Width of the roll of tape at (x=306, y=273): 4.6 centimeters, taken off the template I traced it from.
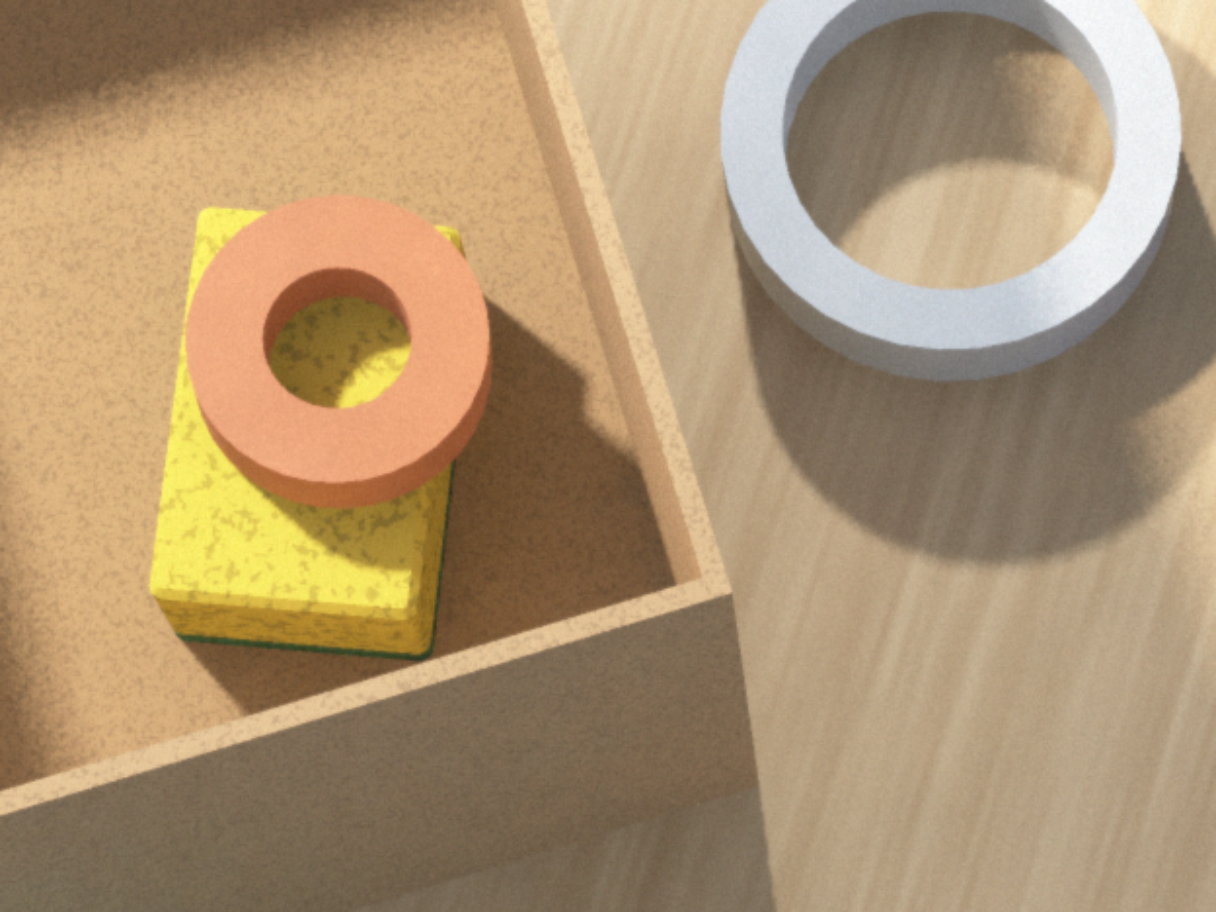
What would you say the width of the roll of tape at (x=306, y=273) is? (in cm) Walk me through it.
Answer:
Physical size ≈ 4.6 cm (as stated)
So the width is 4.6 cm.
